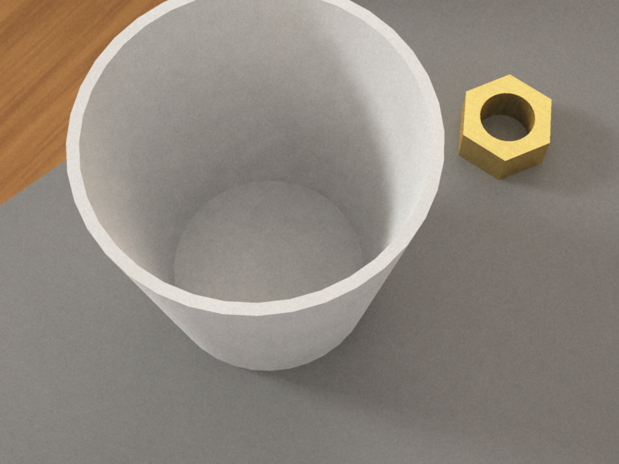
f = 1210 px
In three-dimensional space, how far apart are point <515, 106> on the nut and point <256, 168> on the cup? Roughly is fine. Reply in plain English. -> Straight-line distance, point <515, 106> on the nut to point <256, 168> on the cup: 8cm.
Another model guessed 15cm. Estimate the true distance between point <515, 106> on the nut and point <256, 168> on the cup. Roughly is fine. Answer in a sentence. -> The distance from point <515, 106> on the nut to point <256, 168> on the cup is 8cm.
